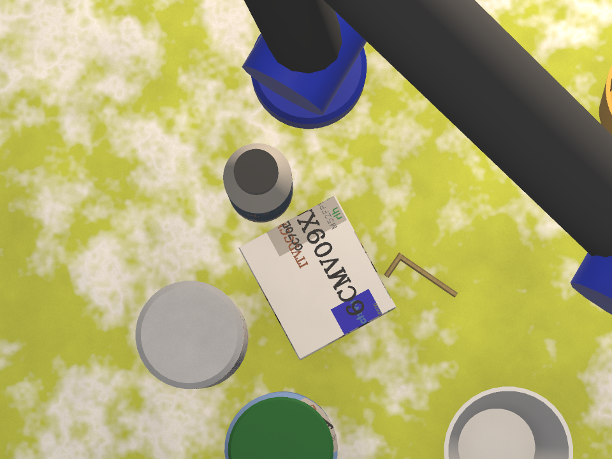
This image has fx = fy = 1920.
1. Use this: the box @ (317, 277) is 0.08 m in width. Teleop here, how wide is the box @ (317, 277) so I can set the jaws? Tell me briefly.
Width-wise, the box @ (317, 277) comes in at 0.08 m.
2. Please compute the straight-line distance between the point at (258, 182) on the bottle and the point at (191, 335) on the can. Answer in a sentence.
A string stretched from the point at (258, 182) on the bottle to the point at (191, 335) on the can would measure 0.12 m.
